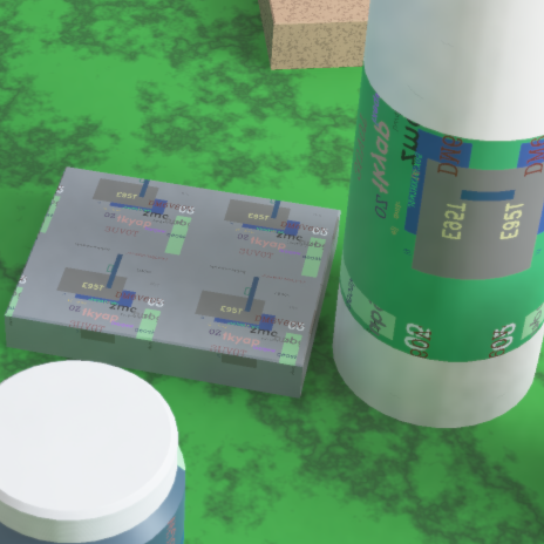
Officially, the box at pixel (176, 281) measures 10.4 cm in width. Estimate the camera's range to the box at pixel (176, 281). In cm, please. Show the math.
Physical size = 10.4 cm (as stated)
Edge pixels: (30, 253), (322, 304)
Size in the image = √((322 − 30)² + (304 − 253)²) = 296 px
Focal length ≈ 1830 px
Distance from the camera = focal length × physical size ÷ size in the image = 1830 × 10.4 ÷ 296 = 64.3 cm
